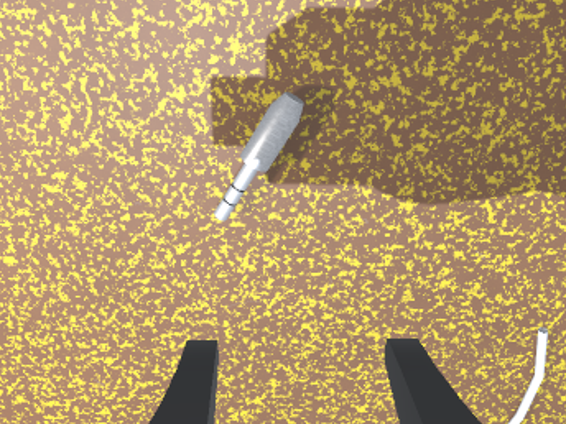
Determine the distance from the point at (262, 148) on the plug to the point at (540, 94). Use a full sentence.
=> The vector from the point at (262, 148) on the plug to the point at (540, 94) has a length of 112 mm.
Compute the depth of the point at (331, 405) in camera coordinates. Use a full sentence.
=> The camera sees the point at (331, 405) at a depth of 288 mm.
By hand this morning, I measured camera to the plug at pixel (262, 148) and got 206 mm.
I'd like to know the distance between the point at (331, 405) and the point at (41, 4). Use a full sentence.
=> As the crow flies, the point at (331, 405) to the point at (41, 4) is 236 mm.
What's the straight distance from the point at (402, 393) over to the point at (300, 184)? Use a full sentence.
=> As the crow flies, the point at (402, 393) to the point at (300, 184) is 132 mm.
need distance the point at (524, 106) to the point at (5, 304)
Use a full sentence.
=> Measured point to point, the point at (524, 106) and the point at (5, 304) are 253 mm apart.
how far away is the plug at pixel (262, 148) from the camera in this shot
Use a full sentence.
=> The distance between the lens and the plug at pixel (262, 148) is 206 mm.
